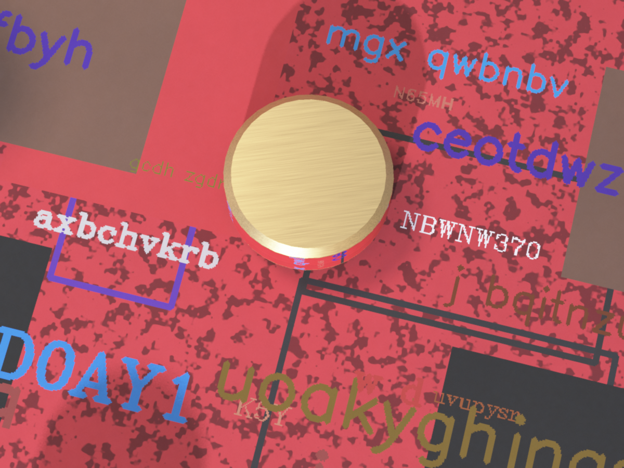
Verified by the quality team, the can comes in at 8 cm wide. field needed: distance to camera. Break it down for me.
Physical size ≈ 8.0 cm (your figure)
Endpoints: (223, 171), (391, 192)
Apparent size = sqrt((391 - 223)^2 + (192 - 171)^2) = 169 px
Focal length ≈ 1540 px
Distance = focal length * physical size / apparent size = 1540 * 8.0 / 169 = 72.9 cm
